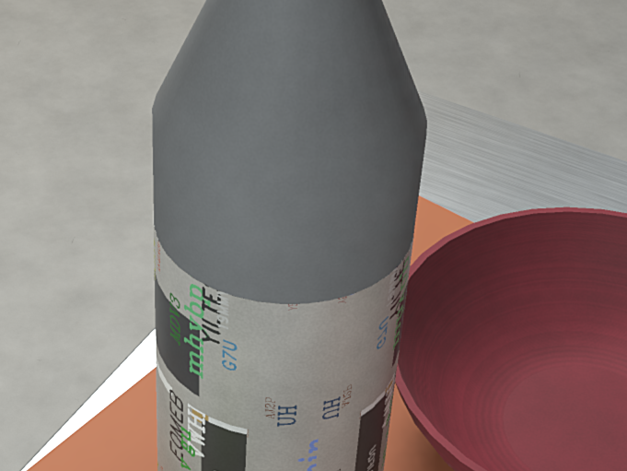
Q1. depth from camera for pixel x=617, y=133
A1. 1823mm

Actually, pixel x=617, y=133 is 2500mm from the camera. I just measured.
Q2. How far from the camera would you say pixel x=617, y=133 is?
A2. 2500mm

